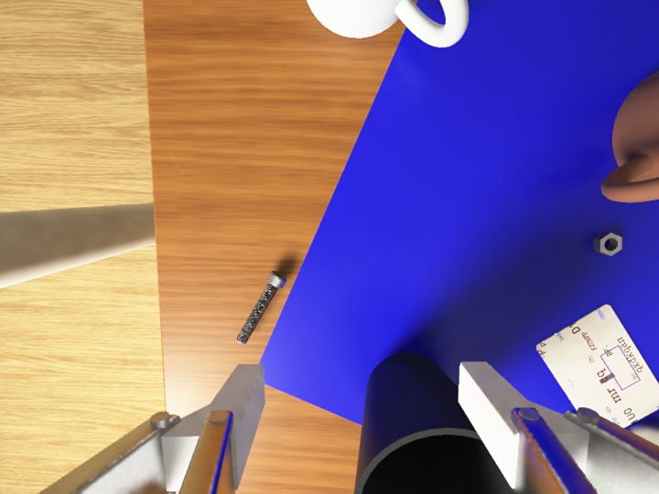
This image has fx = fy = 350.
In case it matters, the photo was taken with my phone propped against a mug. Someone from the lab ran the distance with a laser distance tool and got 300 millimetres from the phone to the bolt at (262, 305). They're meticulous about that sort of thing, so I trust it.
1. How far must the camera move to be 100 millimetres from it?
That comes to 200 millimetres.
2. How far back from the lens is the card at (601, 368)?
308 millimetres from the camera.
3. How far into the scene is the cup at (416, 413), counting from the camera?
That's 211 millimetres.
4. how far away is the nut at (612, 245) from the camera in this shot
That's 287 millimetres.
